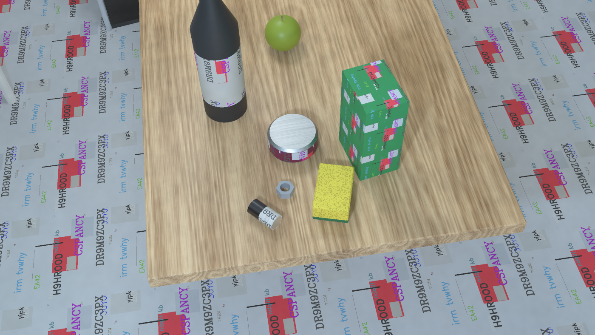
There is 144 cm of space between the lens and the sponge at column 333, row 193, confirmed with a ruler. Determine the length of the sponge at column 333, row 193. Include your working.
Depth = 144.0 cm, as given
Edge pixels: (329, 221), (336, 164)
Apparent span = sqrt((336 - 329)**2 + (221 - 164)**2) = 57 px
Focal length ~ 690 px
Real span = depth * apparent span / focal length = 144.0 * 57 / 690 = 11.9 cm
